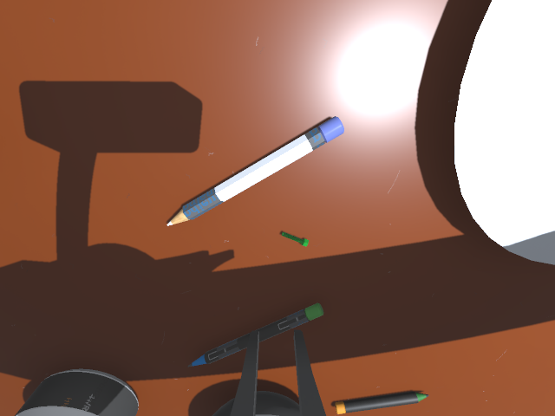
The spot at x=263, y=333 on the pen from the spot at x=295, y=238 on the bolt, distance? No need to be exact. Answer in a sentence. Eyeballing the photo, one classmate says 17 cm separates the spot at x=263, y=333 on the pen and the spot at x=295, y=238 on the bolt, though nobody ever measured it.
Between the spot at x=263, y=333 on the pen and the spot at x=295, y=238 on the bolt, the distance is 8 cm.
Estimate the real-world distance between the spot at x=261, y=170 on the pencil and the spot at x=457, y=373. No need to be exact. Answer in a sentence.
The direct distance between the spot at x=261, y=170 on the pencil and the spot at x=457, y=373 works out to 26 cm.
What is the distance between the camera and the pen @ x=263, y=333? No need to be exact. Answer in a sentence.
The depth of the pen @ x=263, y=333 is 19 cm.
